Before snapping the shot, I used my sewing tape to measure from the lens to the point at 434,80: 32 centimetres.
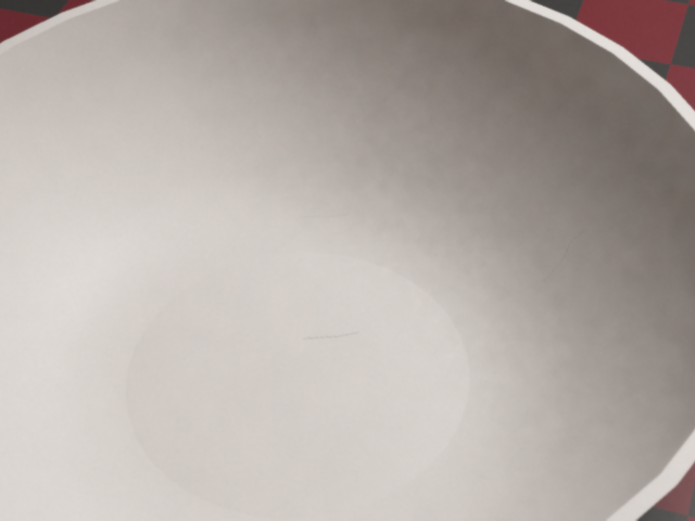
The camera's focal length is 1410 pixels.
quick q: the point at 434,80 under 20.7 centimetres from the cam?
nope
